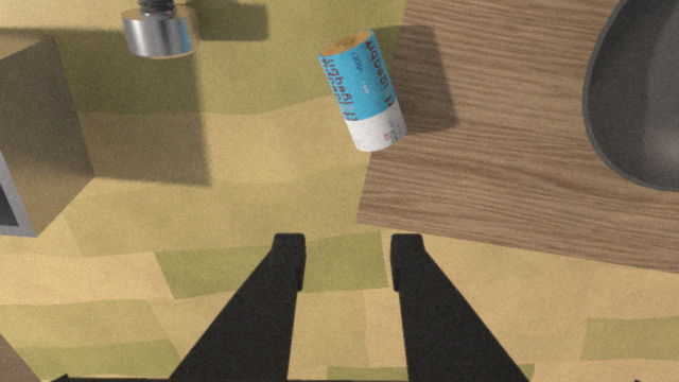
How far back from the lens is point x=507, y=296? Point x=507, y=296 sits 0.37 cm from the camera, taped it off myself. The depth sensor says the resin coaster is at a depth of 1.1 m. About 0.37 m, going by the photo. Is 0.37 cm a typo?
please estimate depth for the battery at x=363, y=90 approximately 0.241 m
